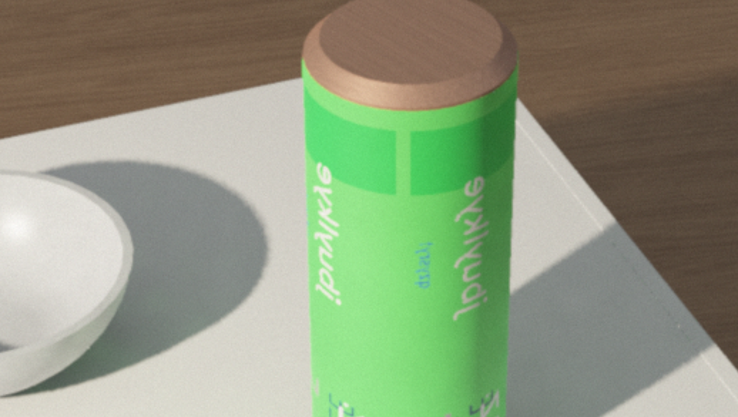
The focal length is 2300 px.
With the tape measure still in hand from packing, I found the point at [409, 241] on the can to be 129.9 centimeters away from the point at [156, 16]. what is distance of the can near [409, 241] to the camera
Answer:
About 79.3 centimeters
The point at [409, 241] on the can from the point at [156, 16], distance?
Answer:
129.9 centimeters
